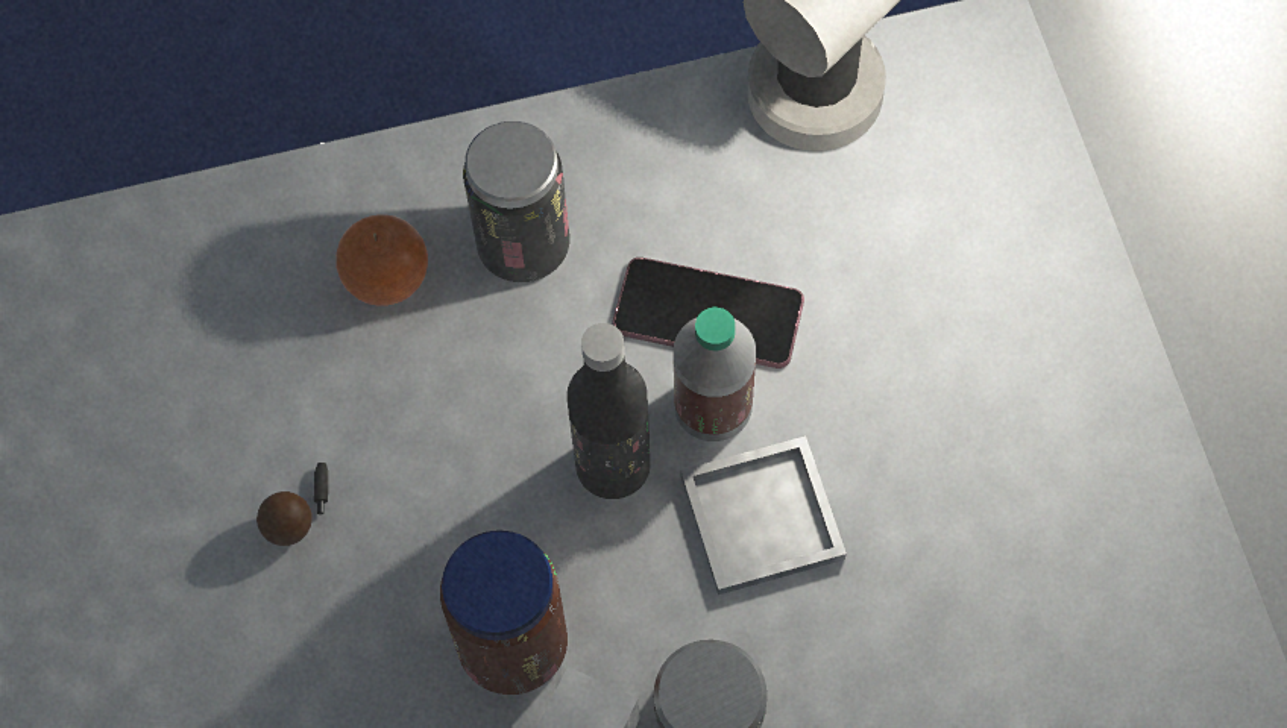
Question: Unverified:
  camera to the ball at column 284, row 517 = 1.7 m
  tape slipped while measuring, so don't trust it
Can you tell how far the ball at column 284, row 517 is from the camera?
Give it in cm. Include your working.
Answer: Physical size: about 4.2 cm
Edges: (257, 518), (311, 518)
Size in pixels = 311 - 257 = 54 px
Focal length: about 2120 px
Depth = focal length * physical size / size in pixels = 2120 * 4.2 / 54 = 164.9 cm
